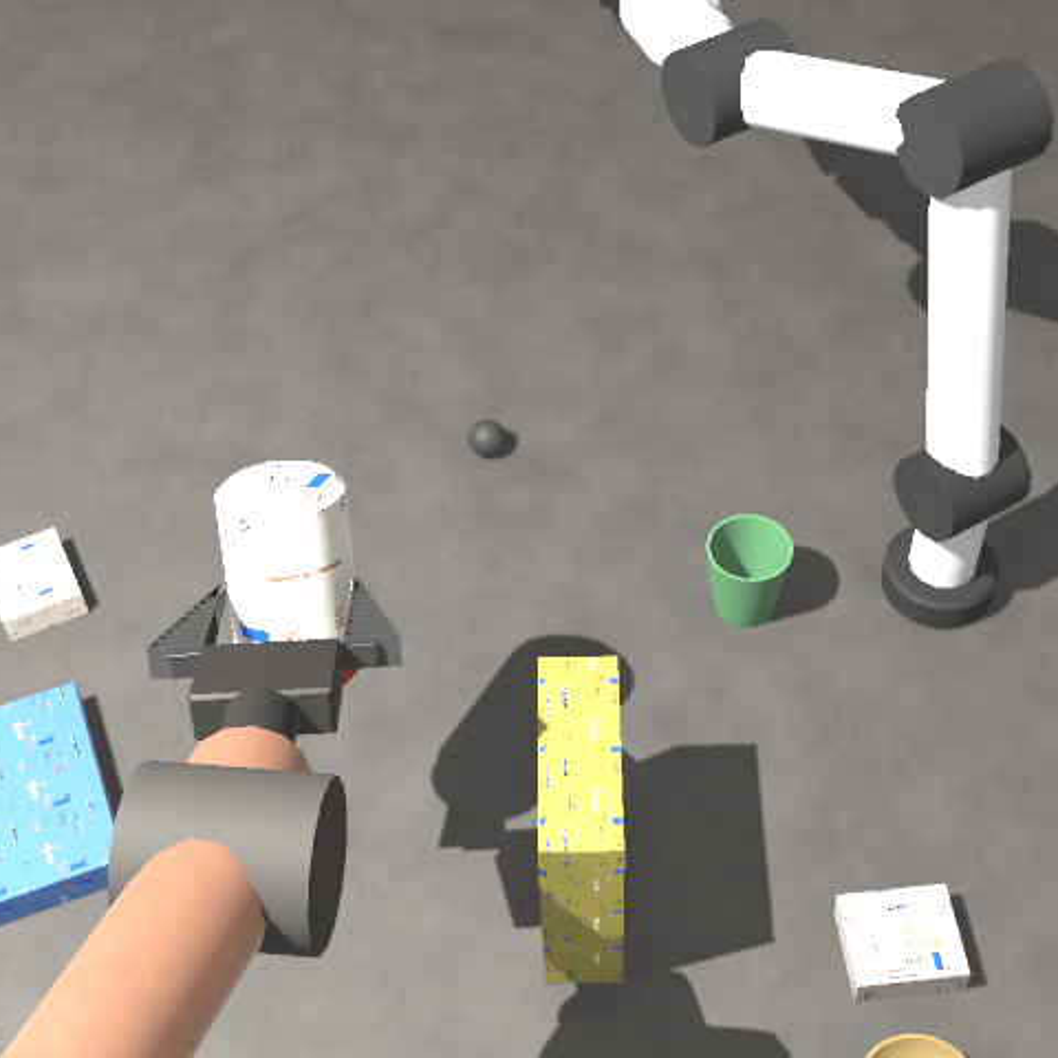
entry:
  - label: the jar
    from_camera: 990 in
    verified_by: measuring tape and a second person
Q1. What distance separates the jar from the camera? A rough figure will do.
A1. I think there's been a mix-up: it looks like 44 in, not 990 in.

